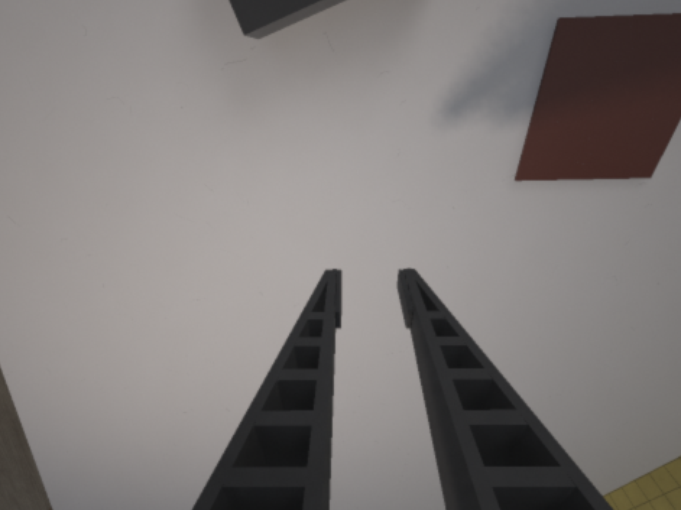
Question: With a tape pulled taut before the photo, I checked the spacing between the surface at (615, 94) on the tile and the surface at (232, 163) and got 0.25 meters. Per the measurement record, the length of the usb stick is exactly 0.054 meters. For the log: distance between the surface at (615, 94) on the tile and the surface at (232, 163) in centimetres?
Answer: 25 cm

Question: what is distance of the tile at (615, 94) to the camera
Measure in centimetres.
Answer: approximately 17.9 cm

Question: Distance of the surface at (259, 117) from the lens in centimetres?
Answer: approximately 19.7 cm

